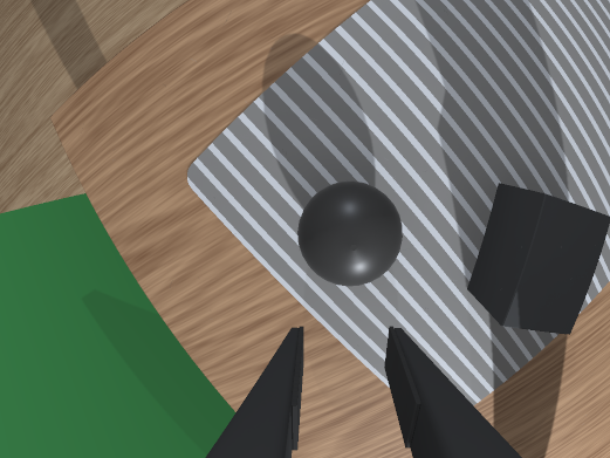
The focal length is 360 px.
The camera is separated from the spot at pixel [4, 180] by 103.3 cm.
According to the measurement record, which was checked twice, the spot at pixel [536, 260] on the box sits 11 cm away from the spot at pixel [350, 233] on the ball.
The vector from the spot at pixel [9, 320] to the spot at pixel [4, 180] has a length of 101 cm.
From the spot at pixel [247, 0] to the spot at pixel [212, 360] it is 27.2 cm.
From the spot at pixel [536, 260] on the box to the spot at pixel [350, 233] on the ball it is 11 cm.
